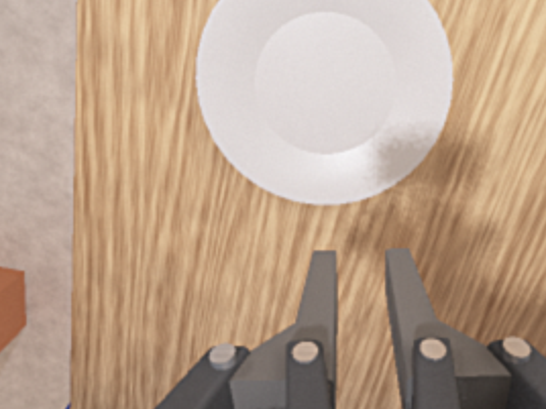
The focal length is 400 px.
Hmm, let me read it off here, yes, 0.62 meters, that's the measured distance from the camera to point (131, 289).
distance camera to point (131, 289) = 0.62 meters.
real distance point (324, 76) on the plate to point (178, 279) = 0.348 meters.
